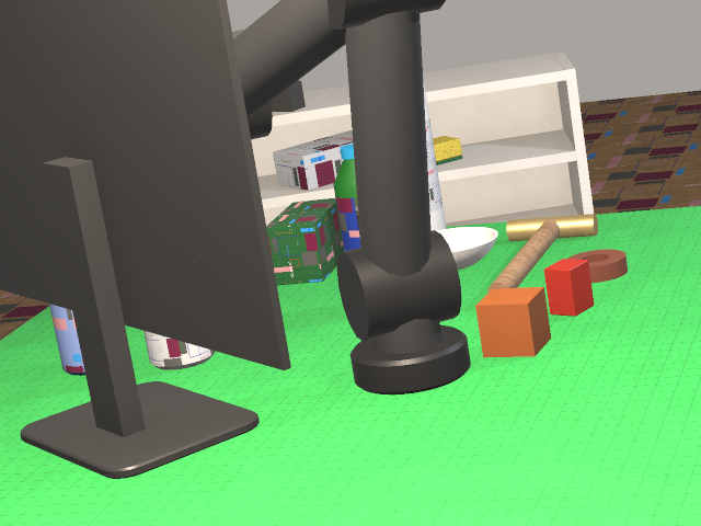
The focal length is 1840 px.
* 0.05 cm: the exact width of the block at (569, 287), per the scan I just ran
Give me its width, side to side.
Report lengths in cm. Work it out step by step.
0.05 cm can't be right, so I'll go by the picture.
Depth ≈ 196.7 cm
Opposite edges: (546, 290), (591, 284)
Apparent size = √((591 − 546)² + (290 − 284)²) = 45 px
True size = depth × apparent size / focal length = 196.7 × 45 / 1840 = 4.8 cm
